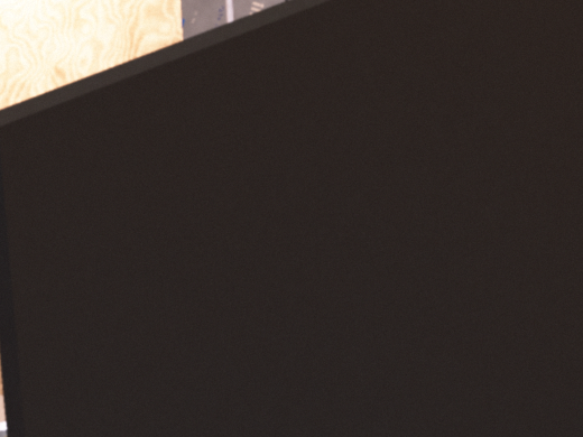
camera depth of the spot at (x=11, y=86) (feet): 8
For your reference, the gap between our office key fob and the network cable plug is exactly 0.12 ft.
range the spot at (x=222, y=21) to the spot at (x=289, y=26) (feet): 4
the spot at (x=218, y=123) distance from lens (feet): 7
